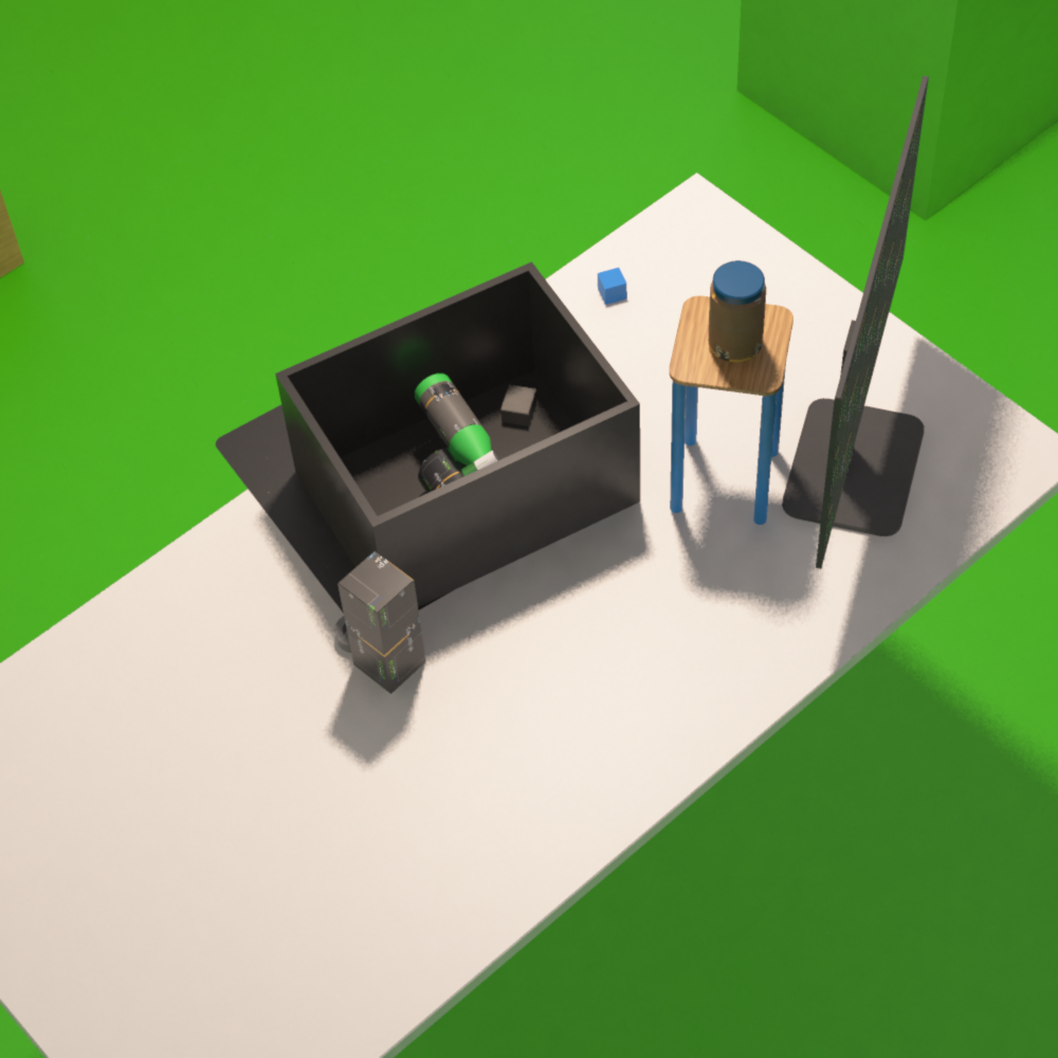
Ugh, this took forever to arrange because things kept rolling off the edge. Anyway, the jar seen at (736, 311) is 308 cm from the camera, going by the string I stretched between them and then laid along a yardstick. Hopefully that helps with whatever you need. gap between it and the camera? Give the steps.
Distance ≈ 308.0 cm (given)
So the depth is 308.0 cm.
